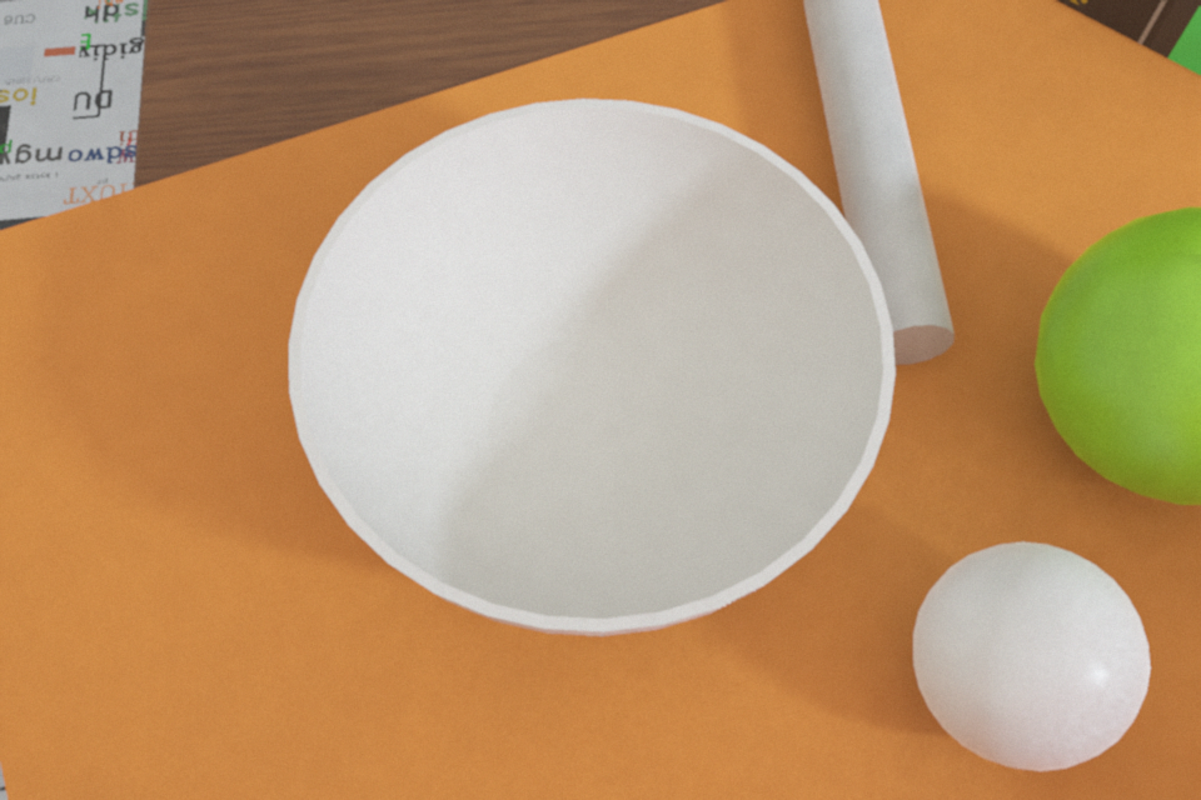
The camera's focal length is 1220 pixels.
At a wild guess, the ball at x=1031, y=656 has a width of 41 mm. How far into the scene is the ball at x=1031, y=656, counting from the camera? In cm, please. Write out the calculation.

Real size ≈ 5.5 cm
Edge pixels: (913, 656), (1149, 656)
Apparent size = 1149 − 913 = 236 px
Depth = focal length × real size ÷ apparent size = 1220 × 5.5 ÷ 236 = 28.4 cm
